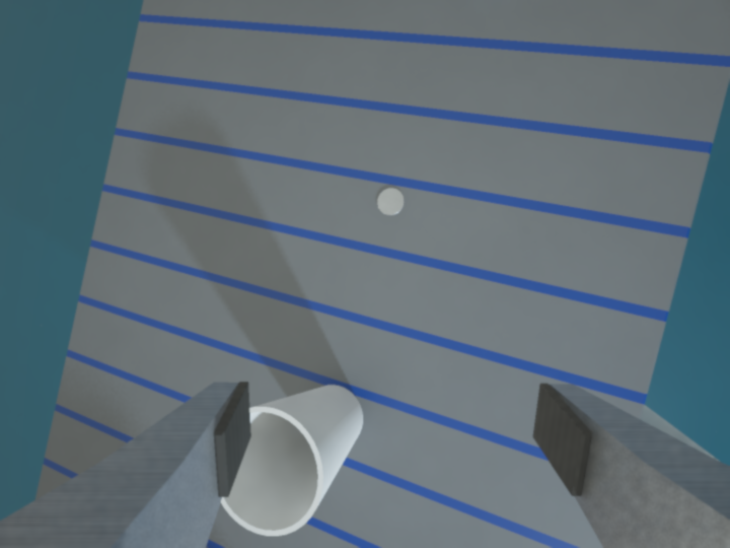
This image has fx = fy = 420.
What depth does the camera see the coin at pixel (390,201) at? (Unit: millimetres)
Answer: 345 mm.
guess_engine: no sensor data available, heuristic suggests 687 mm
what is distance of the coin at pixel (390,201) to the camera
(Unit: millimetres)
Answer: 345 mm.
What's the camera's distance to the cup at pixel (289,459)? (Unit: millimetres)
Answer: 315 mm.
